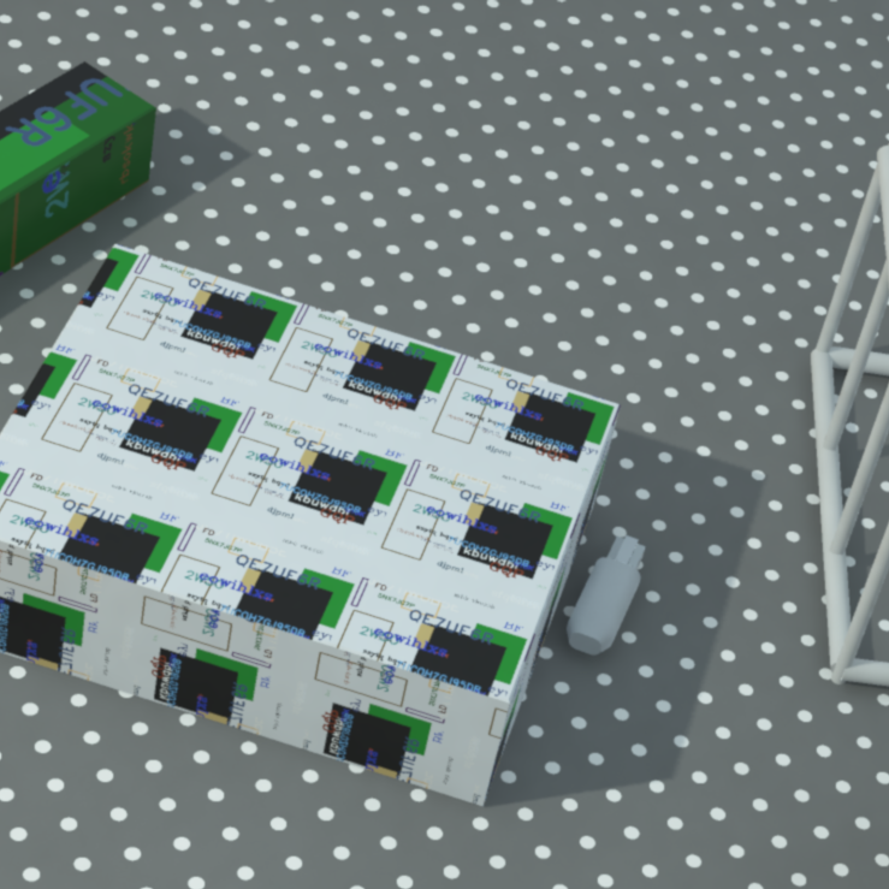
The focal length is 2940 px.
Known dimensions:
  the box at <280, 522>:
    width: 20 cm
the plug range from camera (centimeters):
108
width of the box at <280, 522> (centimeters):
20
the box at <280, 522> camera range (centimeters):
101
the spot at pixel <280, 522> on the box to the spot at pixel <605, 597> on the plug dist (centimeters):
13.3
